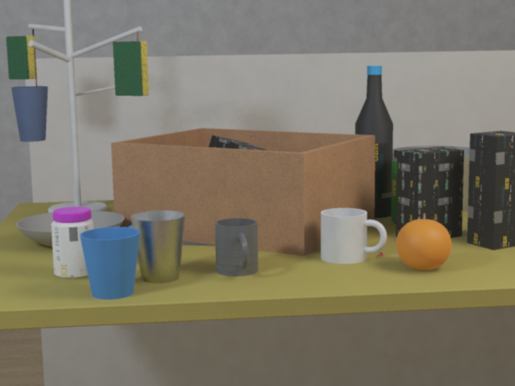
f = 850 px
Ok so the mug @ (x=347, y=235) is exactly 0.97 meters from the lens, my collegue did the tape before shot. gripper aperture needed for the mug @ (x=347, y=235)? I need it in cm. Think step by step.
Distance ≈ 97.0 cm (from the question)
Opposite edges: (321, 236), (386, 236)
Span in the image = 386 − 321 = 65 px
True span = distance × span in the image ÷ focal length = 97.0 × 65 ÷ 850 = 7.4 cm
